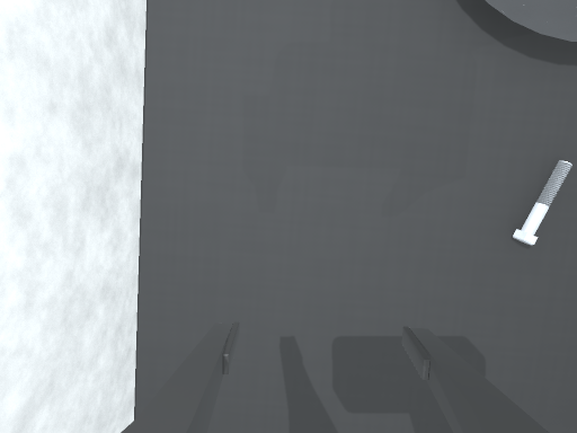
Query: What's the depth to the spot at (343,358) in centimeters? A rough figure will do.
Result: about 26 centimeters
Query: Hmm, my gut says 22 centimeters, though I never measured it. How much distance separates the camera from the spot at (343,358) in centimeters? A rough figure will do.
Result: about 26 centimeters
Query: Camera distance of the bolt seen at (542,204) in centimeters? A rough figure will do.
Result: about 23 centimeters
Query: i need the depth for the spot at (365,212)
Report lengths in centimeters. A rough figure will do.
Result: about 25 centimeters
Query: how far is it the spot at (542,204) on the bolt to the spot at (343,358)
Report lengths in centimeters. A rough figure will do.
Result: about 16 centimeters
